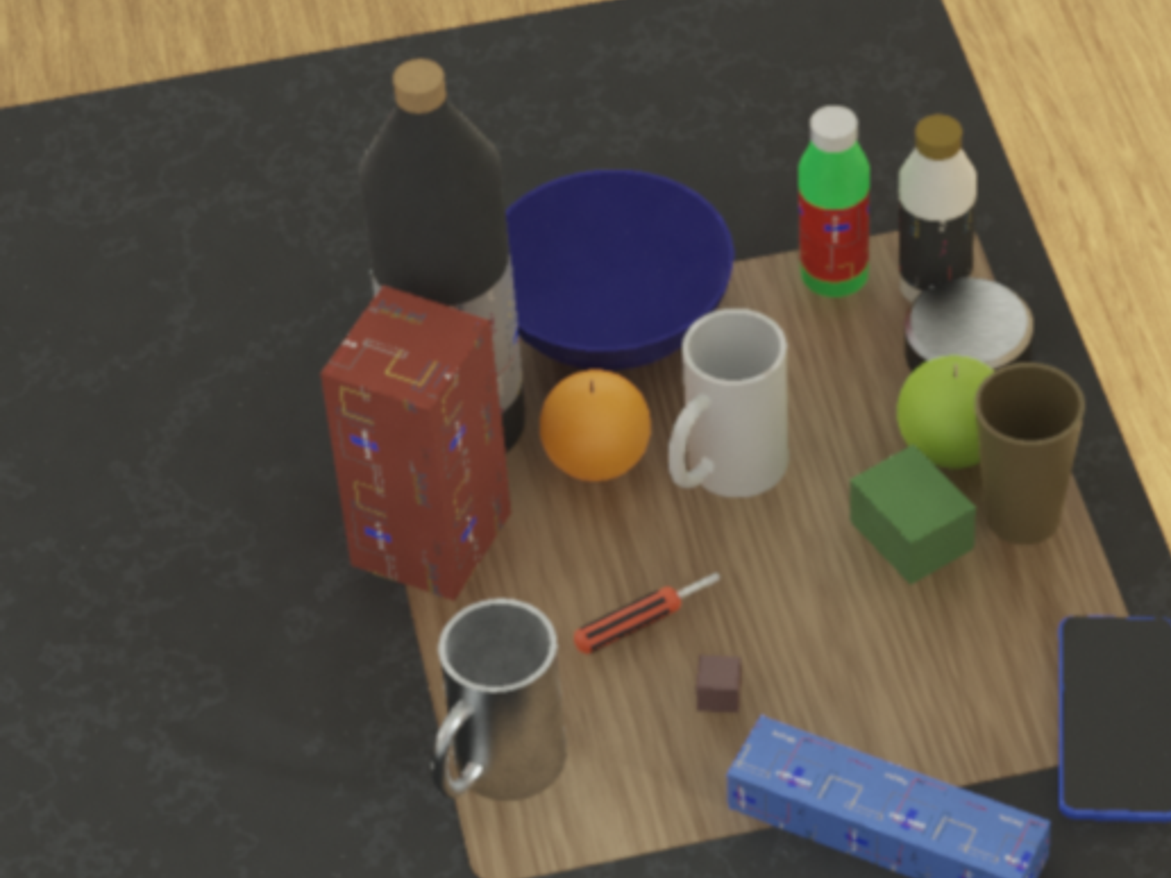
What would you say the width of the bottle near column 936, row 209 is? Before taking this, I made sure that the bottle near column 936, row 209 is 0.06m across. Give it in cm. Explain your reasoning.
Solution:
Real size ≈ 6.0 cm (as stated)
So the width is 6.0 cm.
